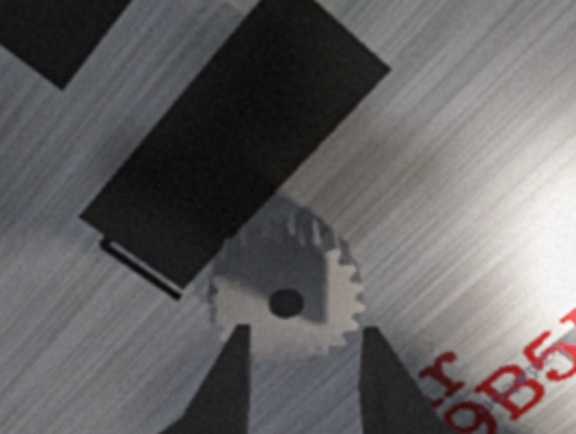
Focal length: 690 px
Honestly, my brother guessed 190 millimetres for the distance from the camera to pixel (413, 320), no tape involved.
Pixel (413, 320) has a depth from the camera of 165 millimetres.
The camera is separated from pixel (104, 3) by 130 millimetres.
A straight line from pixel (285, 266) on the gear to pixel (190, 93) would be 41 millimetres long.
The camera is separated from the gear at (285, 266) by 147 millimetres.
